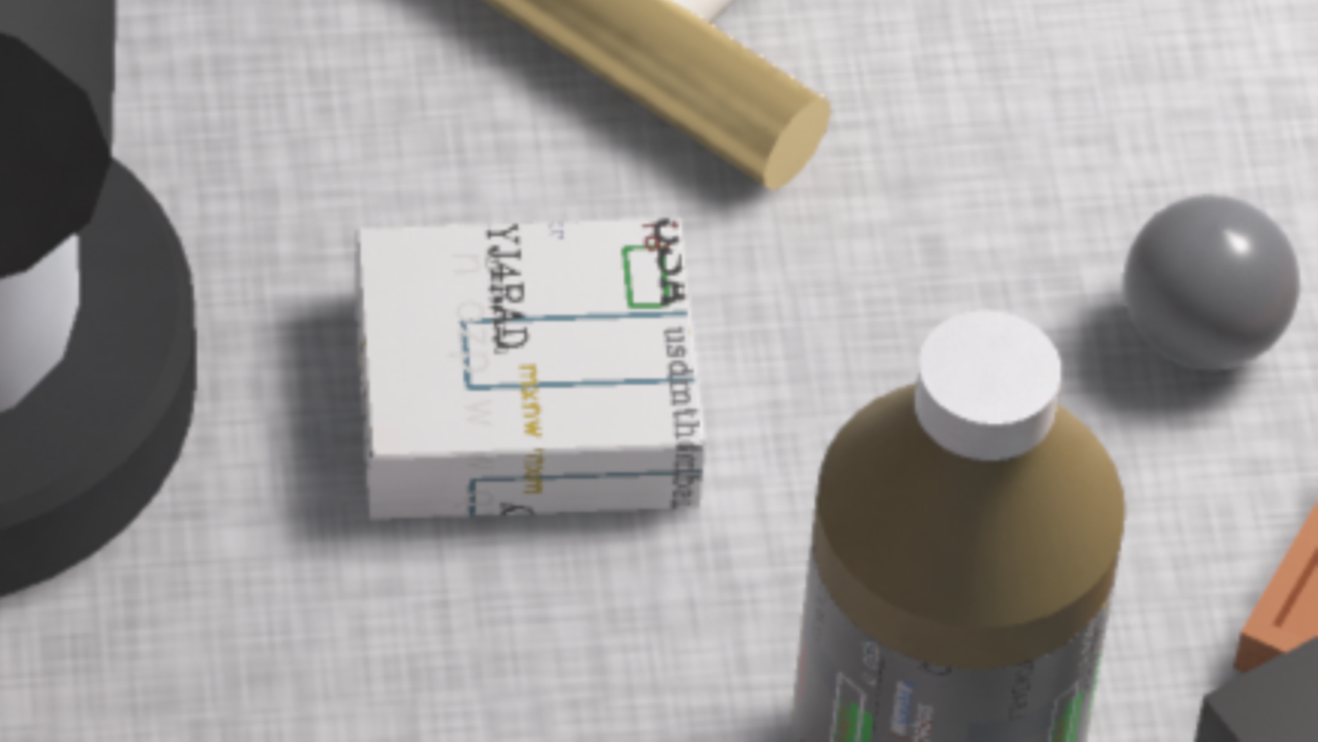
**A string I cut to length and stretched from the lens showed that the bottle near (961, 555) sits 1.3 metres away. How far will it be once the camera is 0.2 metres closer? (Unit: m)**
1.1 metres

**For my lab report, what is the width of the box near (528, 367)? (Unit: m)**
Around 0.08 metres

